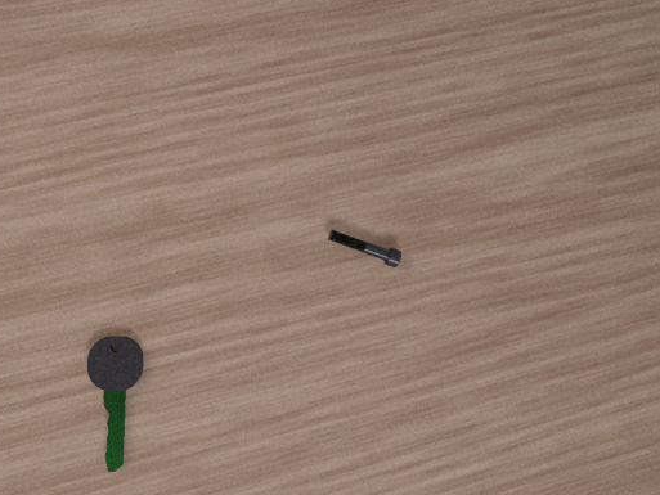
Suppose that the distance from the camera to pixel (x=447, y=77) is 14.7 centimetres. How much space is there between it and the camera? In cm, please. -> 14.7 centimetres.
